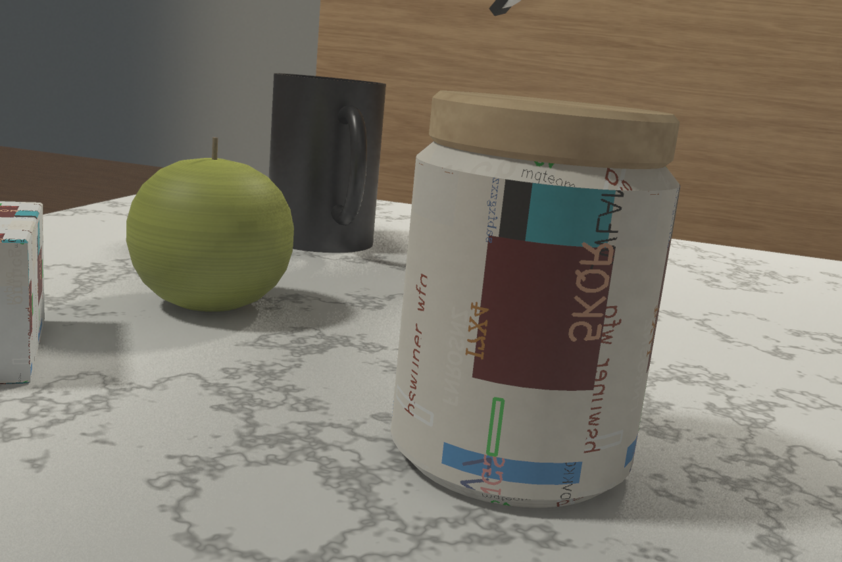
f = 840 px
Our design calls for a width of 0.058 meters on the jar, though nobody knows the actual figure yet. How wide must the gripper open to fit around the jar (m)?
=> 0.075 meters.
